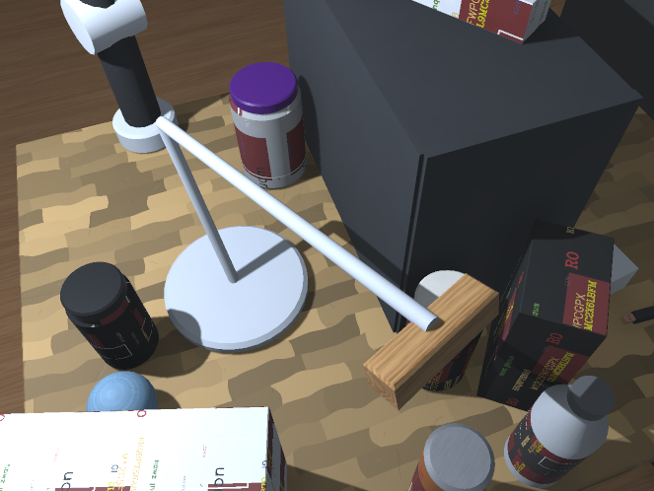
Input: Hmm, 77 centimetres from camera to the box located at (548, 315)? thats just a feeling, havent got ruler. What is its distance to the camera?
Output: 44.7 centimetres
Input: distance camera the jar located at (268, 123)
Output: 66.6 centimetres
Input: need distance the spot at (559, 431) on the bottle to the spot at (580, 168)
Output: 21.6 centimetres
